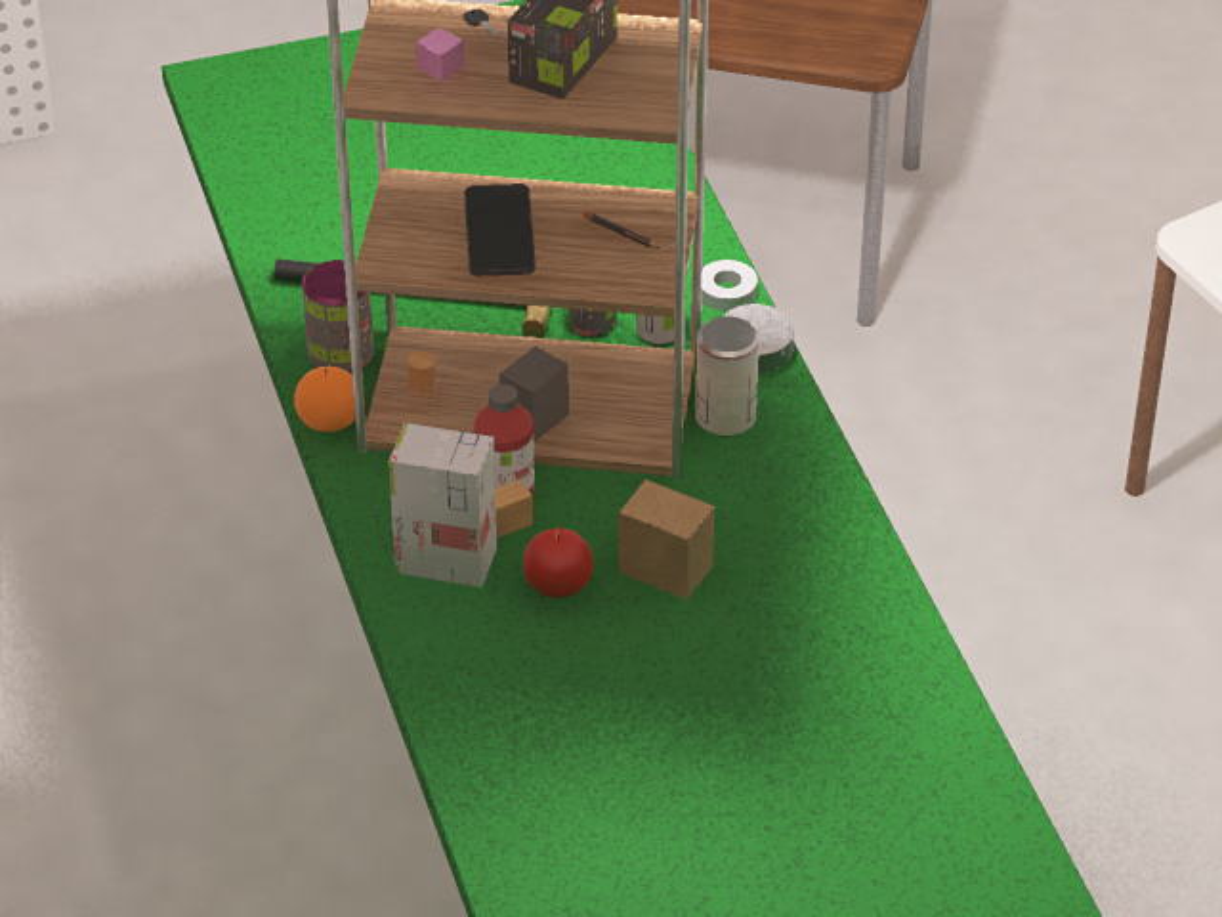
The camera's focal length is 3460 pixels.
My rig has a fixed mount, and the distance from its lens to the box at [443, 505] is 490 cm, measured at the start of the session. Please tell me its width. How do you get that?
Depth = 490.0 cm (as stated)
Endpoints: (392, 505), (493, 505)
Size in the image = 493 − 392 = 101 px
Real size = depth × size in the image / focal length = 490.0 × 101 / 3460 = 14.3 cm
